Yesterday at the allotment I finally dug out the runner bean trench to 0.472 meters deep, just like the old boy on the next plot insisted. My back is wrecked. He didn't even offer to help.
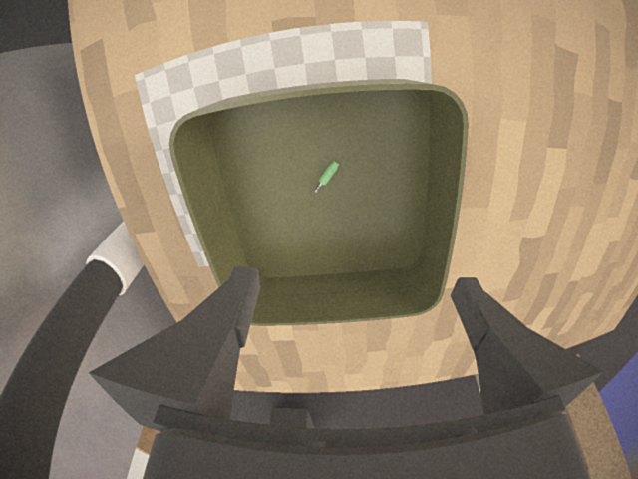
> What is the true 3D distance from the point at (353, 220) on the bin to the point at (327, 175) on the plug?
Roughly 0.069 meters.
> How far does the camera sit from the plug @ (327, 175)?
Roughly 0.302 meters.
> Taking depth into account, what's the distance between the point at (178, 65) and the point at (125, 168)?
Roughly 0.155 meters.
